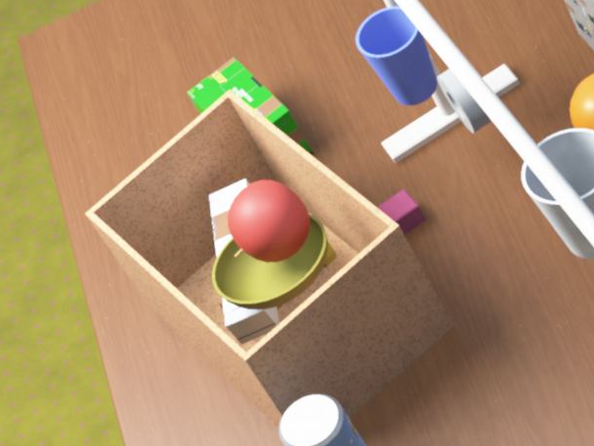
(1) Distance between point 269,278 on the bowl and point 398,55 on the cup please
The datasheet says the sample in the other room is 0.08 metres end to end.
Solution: 0.26 metres
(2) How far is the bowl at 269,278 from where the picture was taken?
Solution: 2.63 metres
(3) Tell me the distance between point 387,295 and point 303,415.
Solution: 0.16 metres
